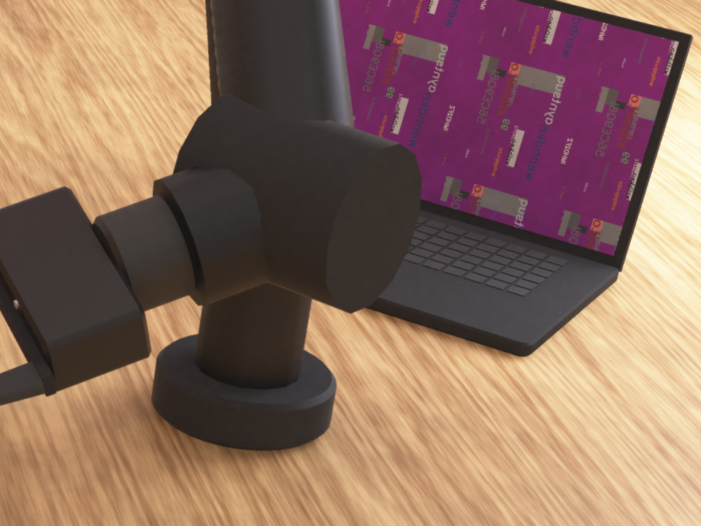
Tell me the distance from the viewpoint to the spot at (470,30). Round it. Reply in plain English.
Along the camera's viewing axis, the spot at (470,30) is 197cm out.

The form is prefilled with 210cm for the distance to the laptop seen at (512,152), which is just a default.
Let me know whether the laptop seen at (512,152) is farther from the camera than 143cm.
yes

